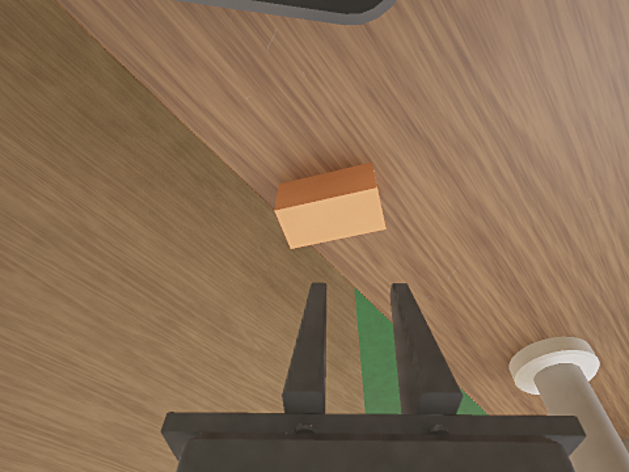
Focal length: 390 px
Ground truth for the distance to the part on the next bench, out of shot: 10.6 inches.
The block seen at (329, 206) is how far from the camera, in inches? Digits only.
10.4
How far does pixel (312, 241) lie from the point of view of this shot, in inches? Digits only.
11.2
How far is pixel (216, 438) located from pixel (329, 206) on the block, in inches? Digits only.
7.3
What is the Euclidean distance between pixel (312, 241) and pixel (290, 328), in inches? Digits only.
23.2
